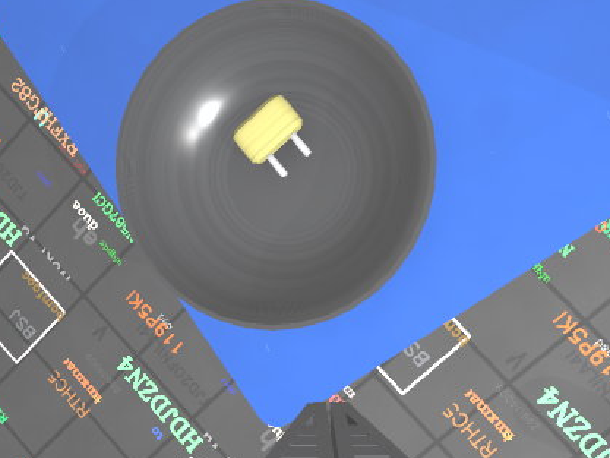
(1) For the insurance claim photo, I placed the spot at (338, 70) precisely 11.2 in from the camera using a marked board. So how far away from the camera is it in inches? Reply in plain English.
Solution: The depth of the spot at (338, 70) is 11.2 in.
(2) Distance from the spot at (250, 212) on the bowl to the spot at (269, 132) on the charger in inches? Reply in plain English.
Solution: Straight-line distance, the spot at (269, 132) on the charger to the spot at (250, 212) on the bowl: 1.7 in.
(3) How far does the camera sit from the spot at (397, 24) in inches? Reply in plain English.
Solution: Measured from the camera, the spot at (397, 24) is 11.6 in away.
